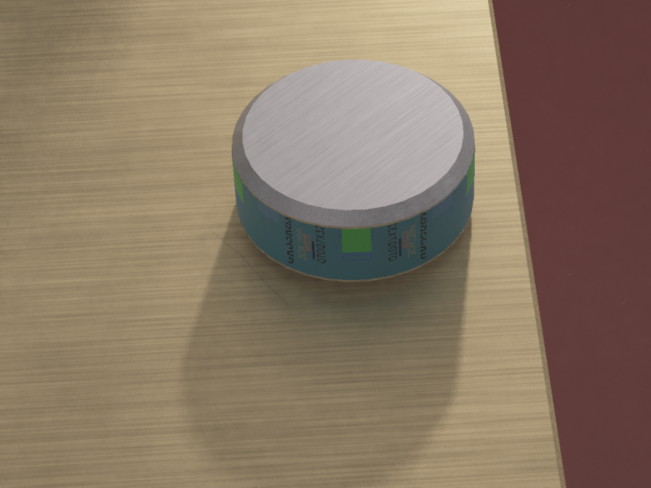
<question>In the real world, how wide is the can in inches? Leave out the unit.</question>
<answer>3.3</answer>
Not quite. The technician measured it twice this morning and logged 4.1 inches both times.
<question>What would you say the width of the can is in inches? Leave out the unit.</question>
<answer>4.1</answer>
